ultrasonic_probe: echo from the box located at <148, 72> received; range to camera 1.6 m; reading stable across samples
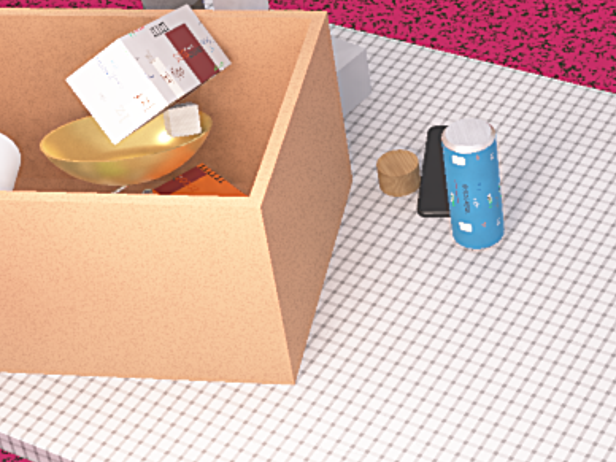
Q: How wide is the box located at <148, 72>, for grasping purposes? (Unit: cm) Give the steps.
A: Depth ≈ 160.0 cm (your figure)
Endpoints: (123, 37), (173, 104)
Size in pixels = √((173 - 123)² + (104 - 37)²) = 84 px
Focal length ≈ 1840 px
Actual size = depth × size in pixels / focal length = 160.0 × 84 / 1840 = 7.3 cm
